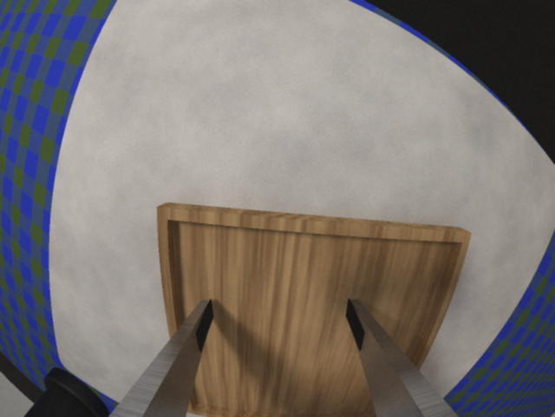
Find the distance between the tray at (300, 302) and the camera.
roughly 14 cm
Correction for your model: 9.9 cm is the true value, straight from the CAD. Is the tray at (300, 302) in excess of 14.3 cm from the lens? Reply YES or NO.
NO
